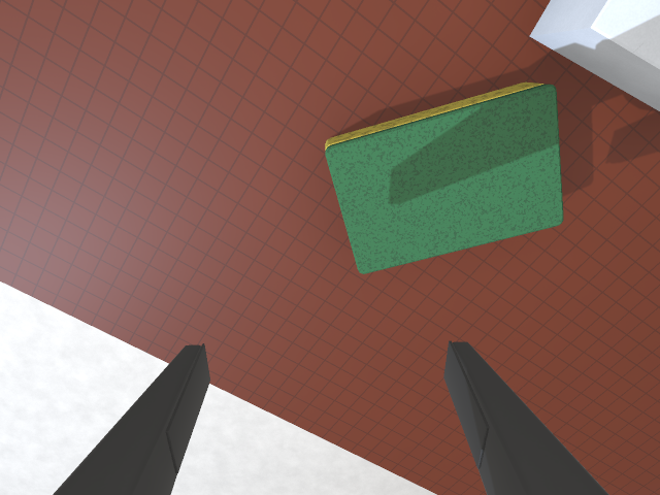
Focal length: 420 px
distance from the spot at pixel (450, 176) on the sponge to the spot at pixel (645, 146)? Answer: It comes to 11.6cm.
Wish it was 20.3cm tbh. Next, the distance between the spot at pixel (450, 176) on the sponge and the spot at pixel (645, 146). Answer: That's roughly 11.6cm.
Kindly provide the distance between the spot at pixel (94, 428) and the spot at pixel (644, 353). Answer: 162.8cm
